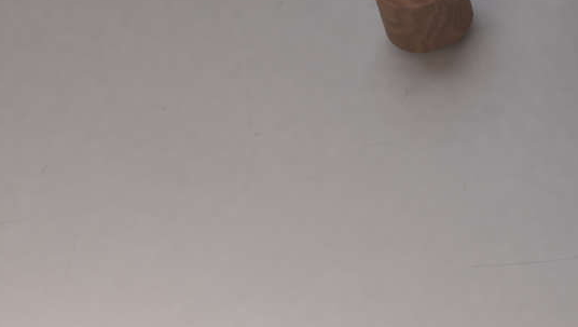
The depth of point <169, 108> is 1119 mm.
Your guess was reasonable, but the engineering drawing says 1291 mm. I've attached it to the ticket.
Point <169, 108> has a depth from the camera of 1291 mm.
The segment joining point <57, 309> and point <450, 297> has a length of 228 mm.
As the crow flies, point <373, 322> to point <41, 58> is 325 mm.
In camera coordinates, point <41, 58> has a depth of 1349 mm.
